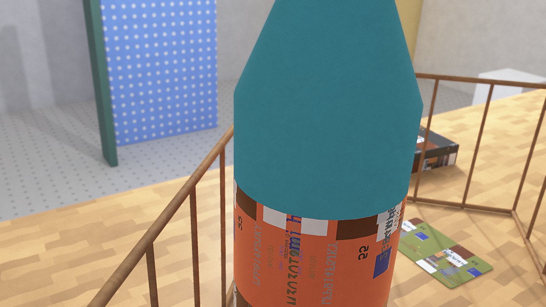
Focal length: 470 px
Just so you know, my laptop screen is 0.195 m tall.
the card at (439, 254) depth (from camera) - 0.401 m
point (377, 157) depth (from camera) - 0.165 m
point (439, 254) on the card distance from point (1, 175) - 2.284 m
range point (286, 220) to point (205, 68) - 2.539 m
